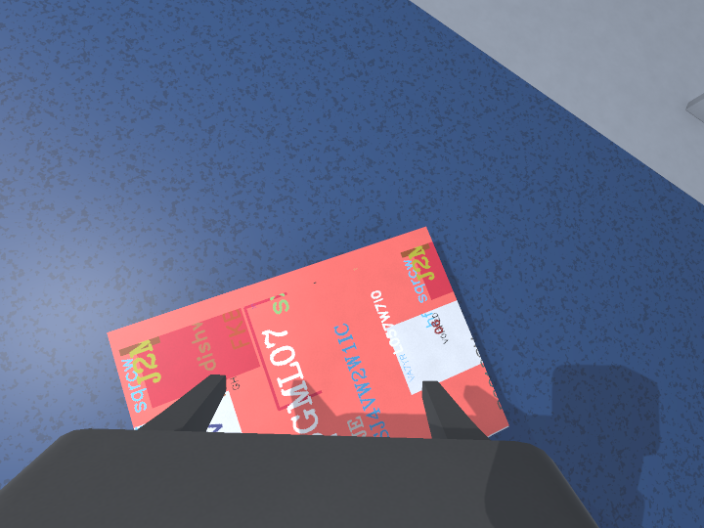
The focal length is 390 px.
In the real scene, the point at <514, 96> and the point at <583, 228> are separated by 0.121 meters, point to point.
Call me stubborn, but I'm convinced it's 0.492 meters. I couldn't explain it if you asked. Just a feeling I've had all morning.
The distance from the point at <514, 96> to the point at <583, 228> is 0.121 meters.
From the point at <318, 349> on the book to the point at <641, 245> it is 0.276 meters.
